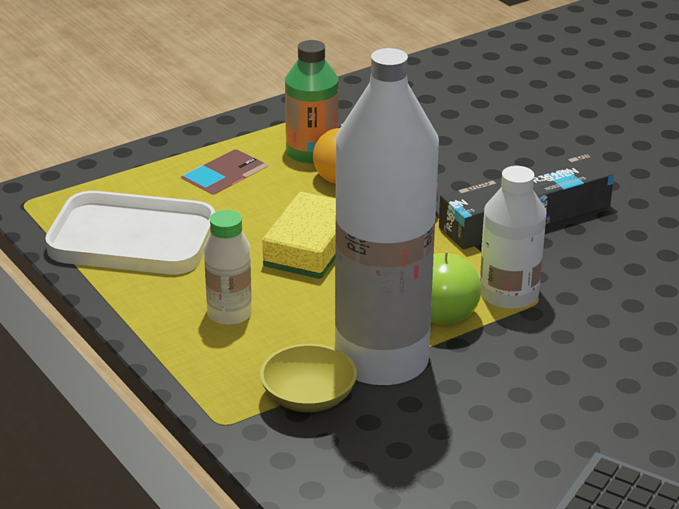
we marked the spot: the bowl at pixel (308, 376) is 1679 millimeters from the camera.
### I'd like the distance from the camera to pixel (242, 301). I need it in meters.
1.754 meters

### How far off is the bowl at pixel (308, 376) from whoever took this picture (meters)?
1.679 meters

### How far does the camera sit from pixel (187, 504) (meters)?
0.741 meters

